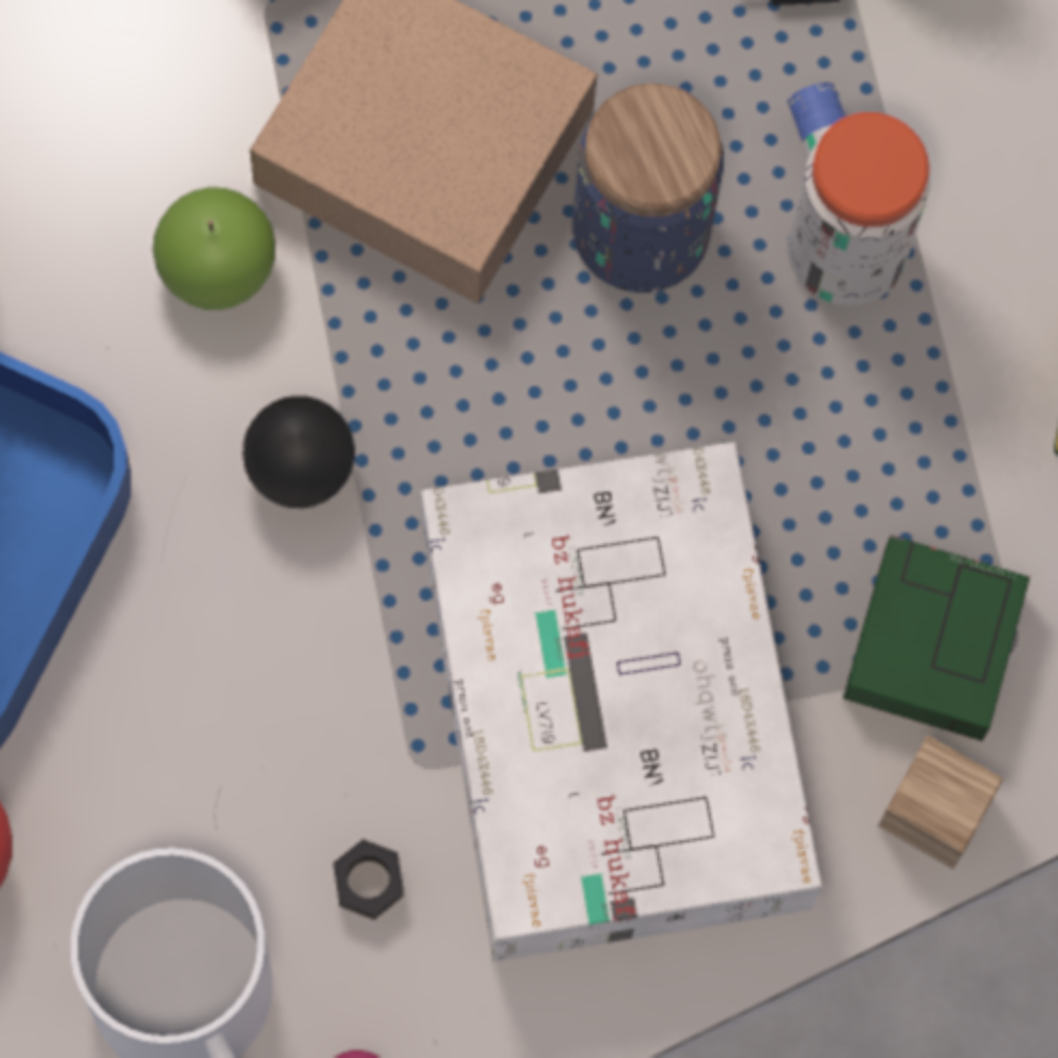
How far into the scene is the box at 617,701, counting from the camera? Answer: Approximately 1.9 metres.
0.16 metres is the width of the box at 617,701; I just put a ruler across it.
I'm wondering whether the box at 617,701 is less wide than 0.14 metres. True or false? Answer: False.
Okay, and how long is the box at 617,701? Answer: It's 0.23 metres long.
